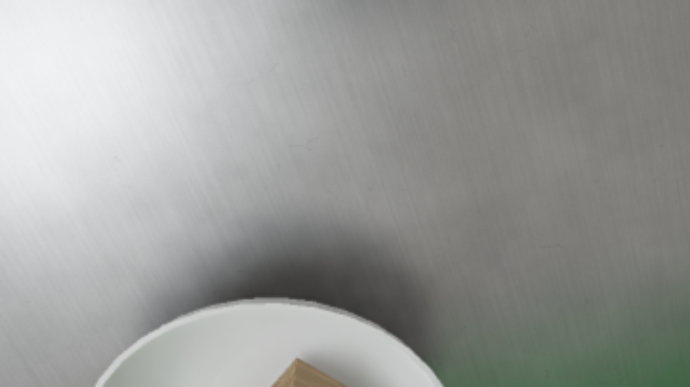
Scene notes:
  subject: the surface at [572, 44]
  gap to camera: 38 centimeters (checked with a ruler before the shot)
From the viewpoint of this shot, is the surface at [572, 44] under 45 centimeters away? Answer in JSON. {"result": true}
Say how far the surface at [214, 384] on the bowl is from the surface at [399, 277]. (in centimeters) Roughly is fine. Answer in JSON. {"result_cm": 14}
